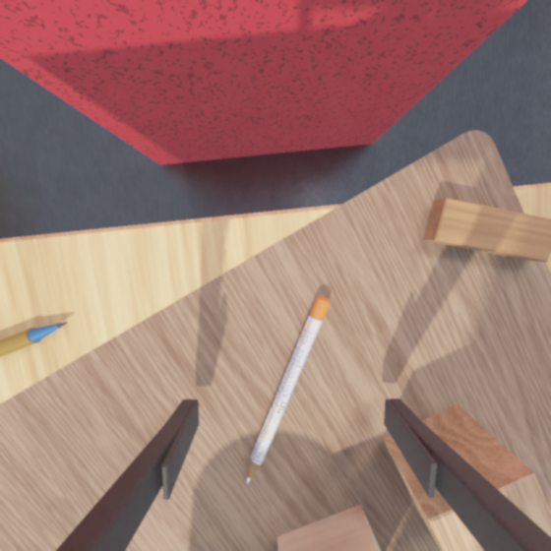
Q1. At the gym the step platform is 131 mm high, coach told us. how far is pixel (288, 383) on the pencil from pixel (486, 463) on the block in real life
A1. Approximately 93 mm.

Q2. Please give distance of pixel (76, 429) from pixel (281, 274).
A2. Approximately 145 mm.

